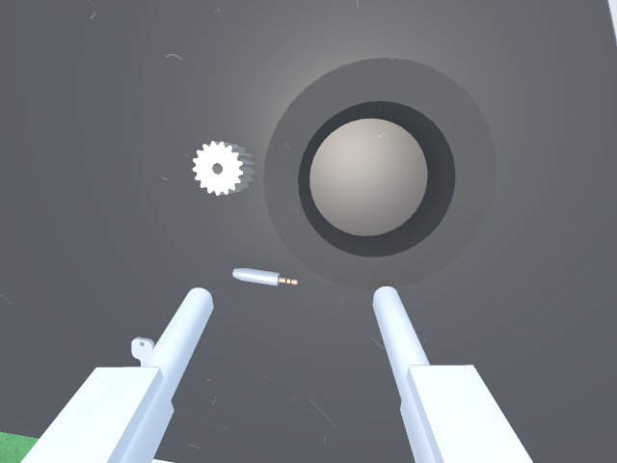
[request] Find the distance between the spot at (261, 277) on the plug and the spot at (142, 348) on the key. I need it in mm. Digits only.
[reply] 128
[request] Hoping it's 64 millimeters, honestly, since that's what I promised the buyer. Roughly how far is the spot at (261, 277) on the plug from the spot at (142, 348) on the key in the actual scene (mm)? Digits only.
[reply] 128
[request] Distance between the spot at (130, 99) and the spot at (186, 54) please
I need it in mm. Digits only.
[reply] 51
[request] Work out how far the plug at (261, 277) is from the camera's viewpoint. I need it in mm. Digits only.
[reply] 202
